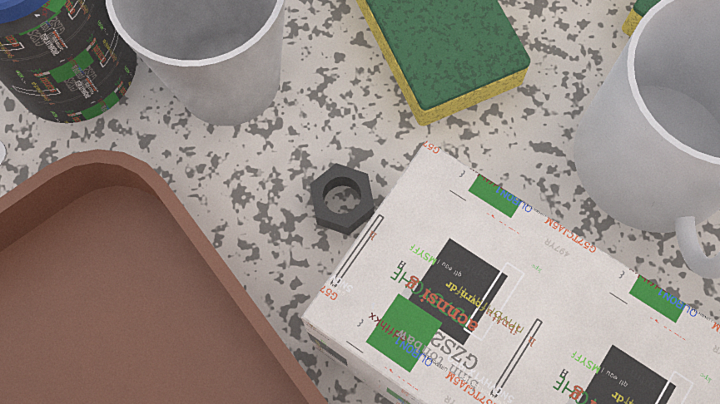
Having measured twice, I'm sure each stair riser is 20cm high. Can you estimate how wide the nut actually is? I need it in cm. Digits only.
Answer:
3.2
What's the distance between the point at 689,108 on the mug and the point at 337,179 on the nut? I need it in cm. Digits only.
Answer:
20.4
